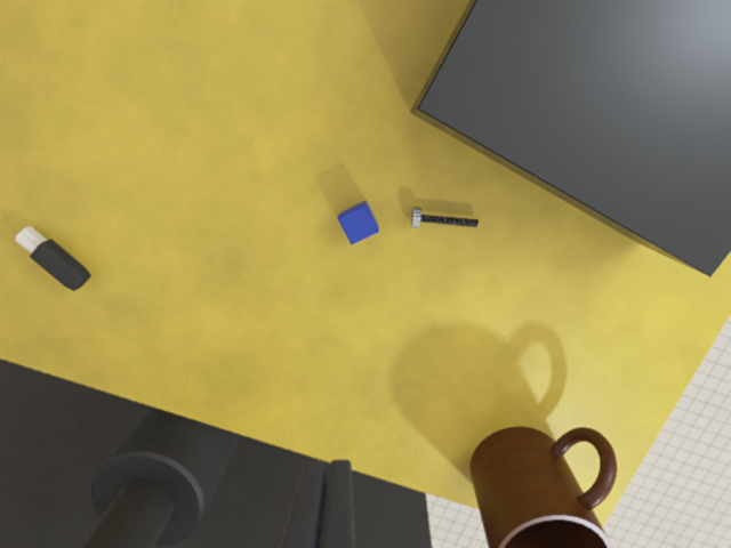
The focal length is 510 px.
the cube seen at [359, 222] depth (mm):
326
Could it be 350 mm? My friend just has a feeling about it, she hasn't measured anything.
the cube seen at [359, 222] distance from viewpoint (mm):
326
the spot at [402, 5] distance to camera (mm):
308
